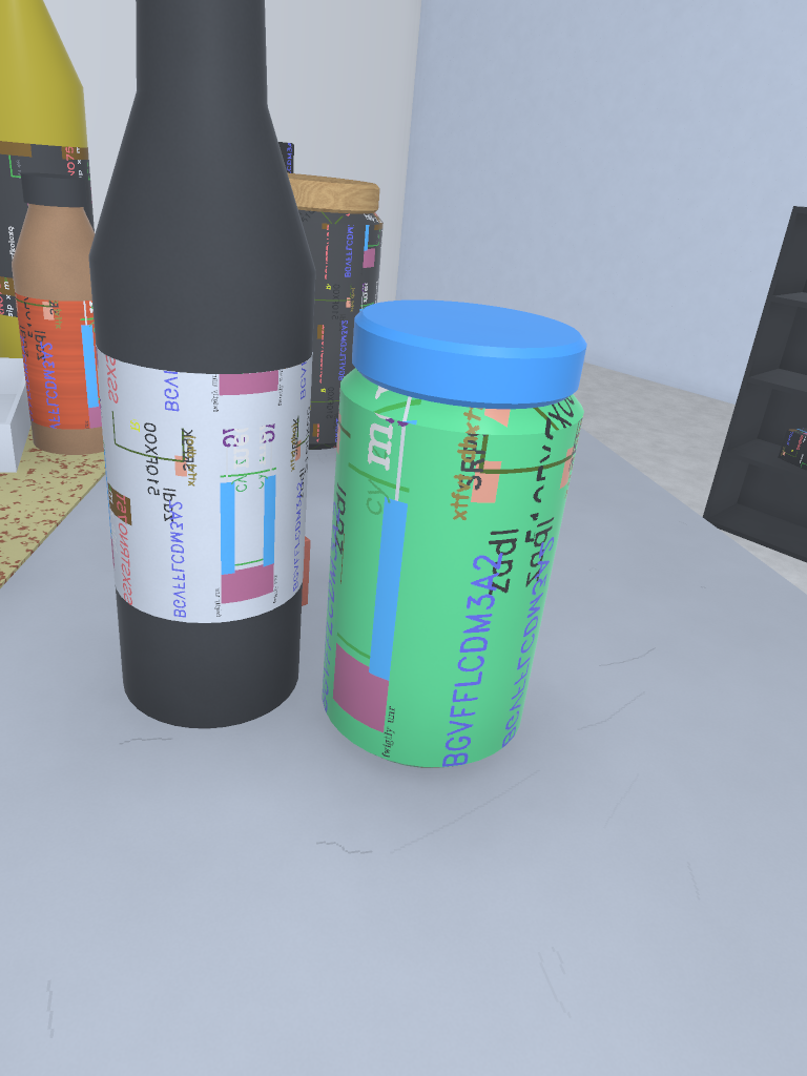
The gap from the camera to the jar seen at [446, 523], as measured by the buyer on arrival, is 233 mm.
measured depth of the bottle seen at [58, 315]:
471 mm
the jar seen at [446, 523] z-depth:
233 mm
